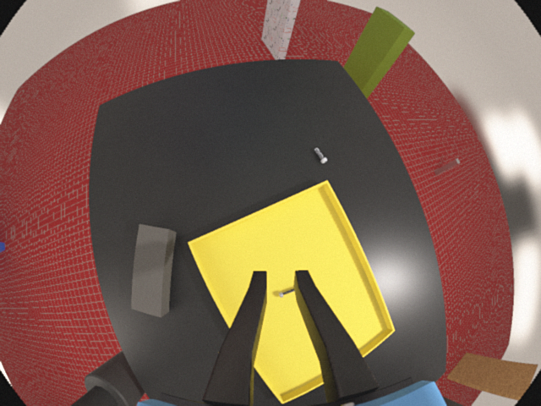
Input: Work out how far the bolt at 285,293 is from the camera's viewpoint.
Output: Its depth is about 21 cm.
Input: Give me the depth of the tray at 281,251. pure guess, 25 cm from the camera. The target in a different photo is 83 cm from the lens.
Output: Estimated at 23 cm.
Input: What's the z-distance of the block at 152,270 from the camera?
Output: Roughly 18 cm.
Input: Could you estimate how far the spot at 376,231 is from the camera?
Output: About 26 cm.
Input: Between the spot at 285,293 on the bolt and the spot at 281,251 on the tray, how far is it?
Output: Roughly 5 cm.
